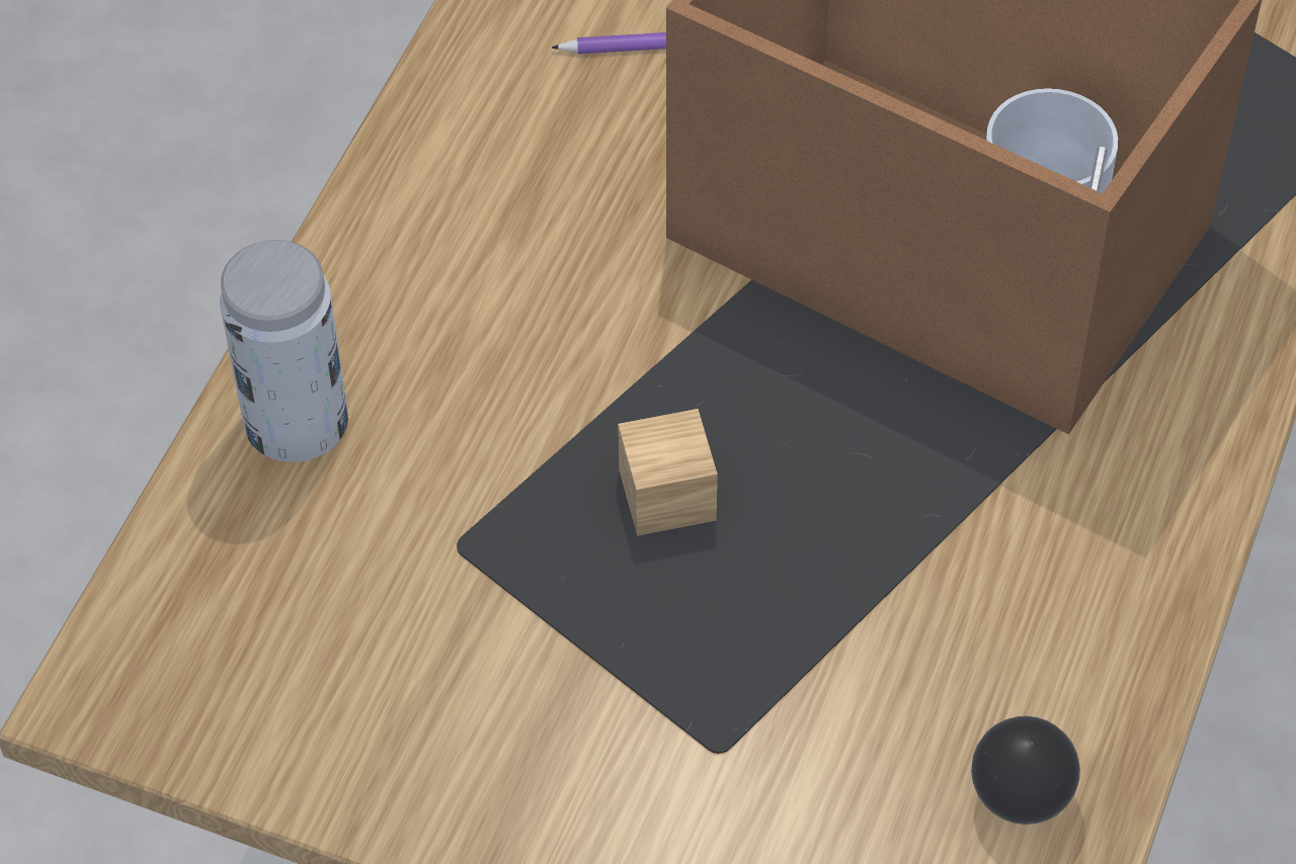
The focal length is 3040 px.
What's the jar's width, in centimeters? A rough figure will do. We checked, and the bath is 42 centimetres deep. Approximately 6 centimetres.
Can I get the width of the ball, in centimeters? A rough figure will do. Approximately 6 centimetres.
